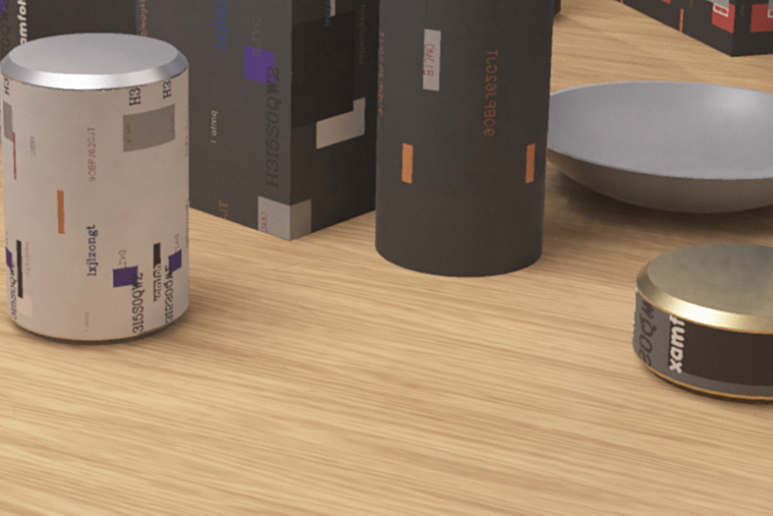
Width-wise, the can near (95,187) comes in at 7.2 cm.
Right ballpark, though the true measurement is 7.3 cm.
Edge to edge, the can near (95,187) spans 7.3 cm.
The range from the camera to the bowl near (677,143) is 99.8 cm.
